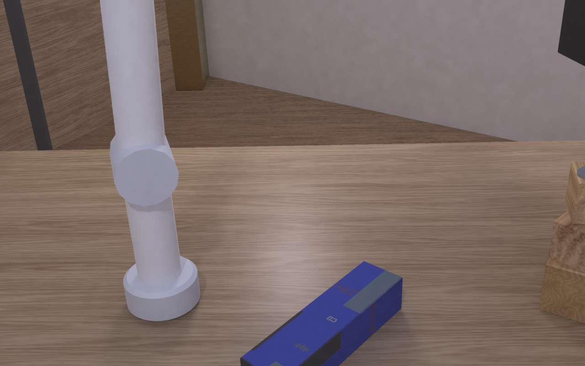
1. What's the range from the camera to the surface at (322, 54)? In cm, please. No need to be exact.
around 356 centimeters
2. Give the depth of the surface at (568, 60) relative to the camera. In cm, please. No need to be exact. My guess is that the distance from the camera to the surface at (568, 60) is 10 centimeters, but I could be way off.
around 289 centimeters
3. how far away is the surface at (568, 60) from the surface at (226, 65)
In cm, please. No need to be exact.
around 184 centimeters
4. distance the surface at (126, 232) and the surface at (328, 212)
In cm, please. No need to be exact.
around 24 centimeters
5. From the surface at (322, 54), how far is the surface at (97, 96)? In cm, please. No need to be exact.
around 112 centimeters
